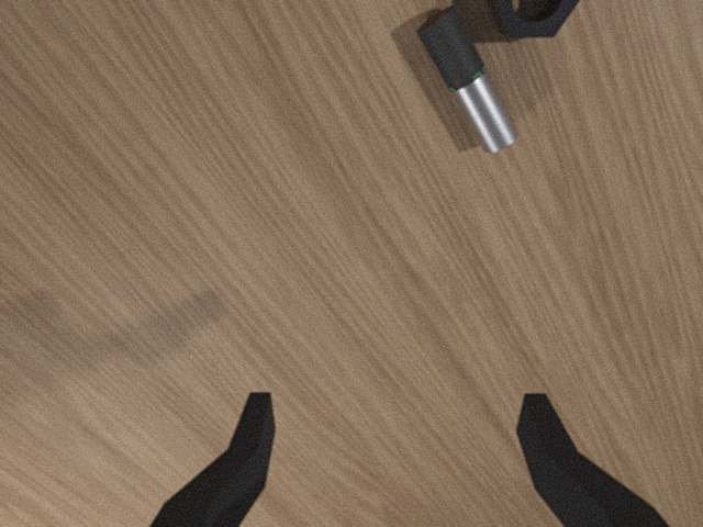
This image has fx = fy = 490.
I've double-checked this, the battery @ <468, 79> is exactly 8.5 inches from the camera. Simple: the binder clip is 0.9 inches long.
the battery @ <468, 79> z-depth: 8.5 inches
